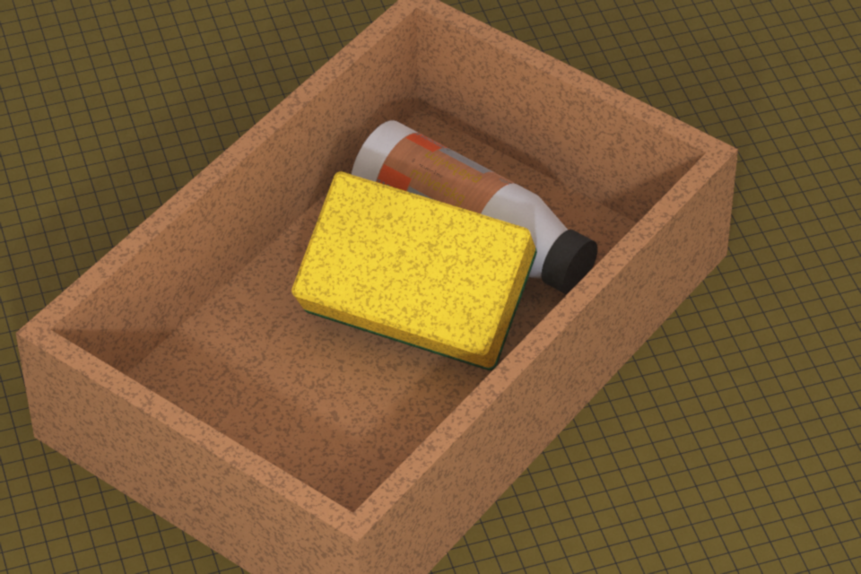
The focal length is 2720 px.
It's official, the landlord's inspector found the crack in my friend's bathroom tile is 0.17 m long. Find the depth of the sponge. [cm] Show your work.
Actual size ≈ 7.0 cm
Endpoints: (392, 339), (436, 201)
Size in pixels = sqrt((436 - 392)^2 + (339 - 201)^2) = 145 px
Distance = focal length * actual size / size in pixels = 2720 * 7.0 / 145 = 131.3 cm
